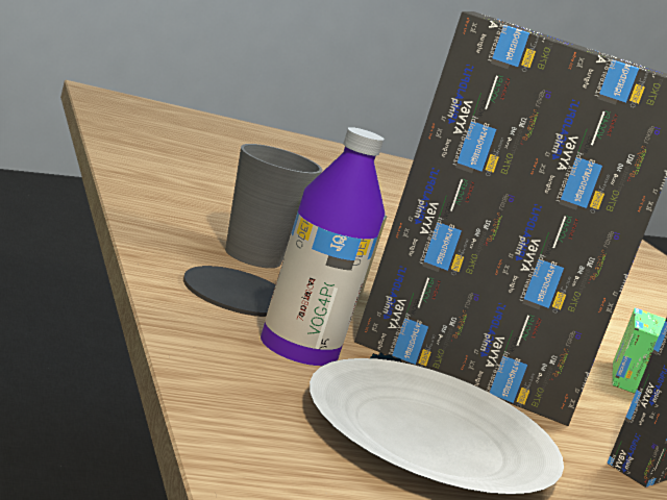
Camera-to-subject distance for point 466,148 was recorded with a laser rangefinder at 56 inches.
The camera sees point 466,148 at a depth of 56 inches.
